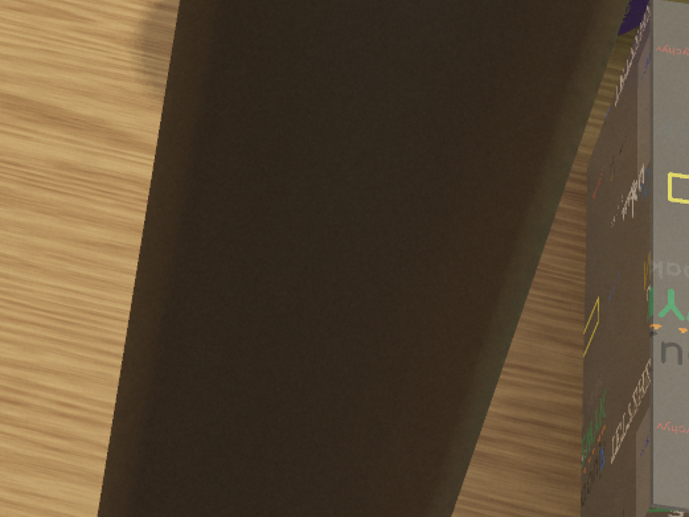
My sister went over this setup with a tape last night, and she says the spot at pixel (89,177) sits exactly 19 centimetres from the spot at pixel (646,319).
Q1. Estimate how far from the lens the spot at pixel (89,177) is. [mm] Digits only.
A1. 722

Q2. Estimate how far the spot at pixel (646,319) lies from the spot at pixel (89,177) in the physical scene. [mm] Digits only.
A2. 190

